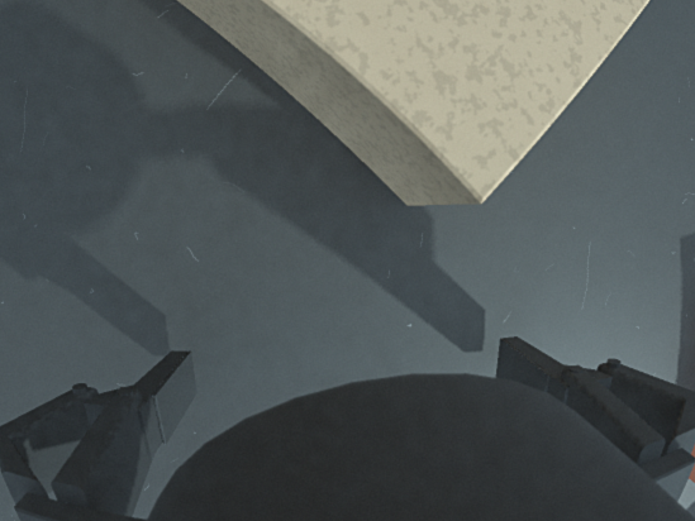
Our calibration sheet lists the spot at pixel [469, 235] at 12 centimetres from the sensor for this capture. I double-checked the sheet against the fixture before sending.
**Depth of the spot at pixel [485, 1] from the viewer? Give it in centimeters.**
5.6

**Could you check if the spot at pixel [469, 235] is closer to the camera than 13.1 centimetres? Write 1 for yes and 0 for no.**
1

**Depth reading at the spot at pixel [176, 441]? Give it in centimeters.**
12.3

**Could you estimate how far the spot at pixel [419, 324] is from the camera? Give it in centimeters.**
12.3

